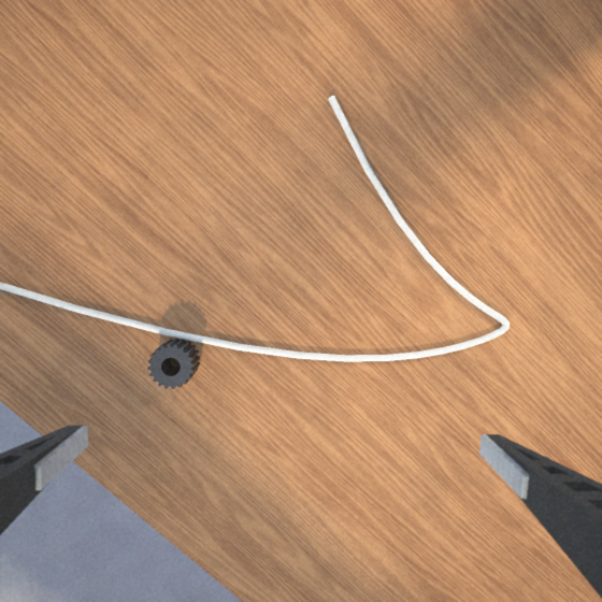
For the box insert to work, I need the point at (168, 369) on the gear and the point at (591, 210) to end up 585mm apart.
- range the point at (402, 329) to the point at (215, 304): 144mm
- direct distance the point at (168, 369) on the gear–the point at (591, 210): 340mm
